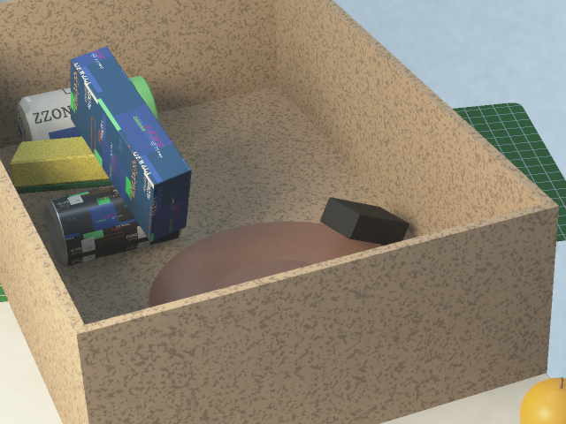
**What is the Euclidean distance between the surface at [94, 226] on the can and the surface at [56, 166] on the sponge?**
About 8.3cm.

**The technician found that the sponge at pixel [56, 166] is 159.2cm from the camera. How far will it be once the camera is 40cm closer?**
119.2cm.

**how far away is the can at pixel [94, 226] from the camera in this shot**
About 154.7cm.

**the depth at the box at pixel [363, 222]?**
About 153.3cm.

